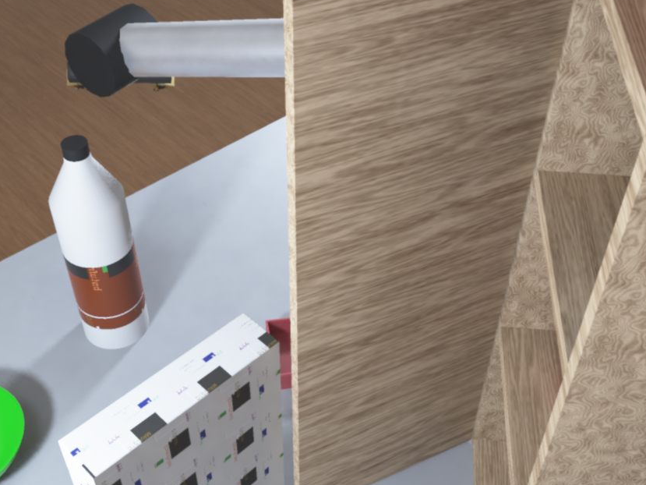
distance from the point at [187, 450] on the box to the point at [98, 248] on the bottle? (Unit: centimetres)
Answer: The distance is about 35.1 centimeters.
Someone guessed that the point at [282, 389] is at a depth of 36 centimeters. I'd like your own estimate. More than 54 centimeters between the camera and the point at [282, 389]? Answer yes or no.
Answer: yes
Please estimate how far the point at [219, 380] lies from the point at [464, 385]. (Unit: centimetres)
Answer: About 32.5 centimeters apart.
